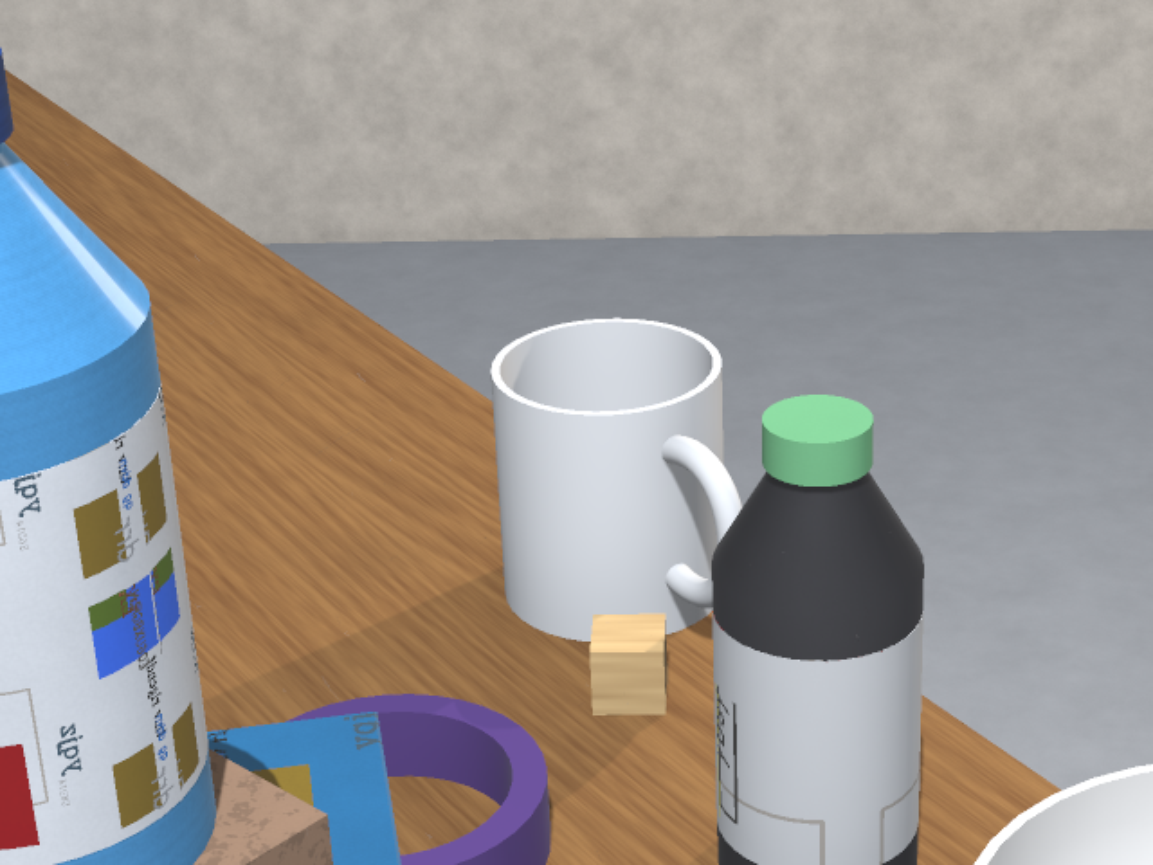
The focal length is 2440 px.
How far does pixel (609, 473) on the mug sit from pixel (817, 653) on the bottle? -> Roughly 16.7 cm.
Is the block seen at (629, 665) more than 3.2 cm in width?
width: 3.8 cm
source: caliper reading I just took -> yes
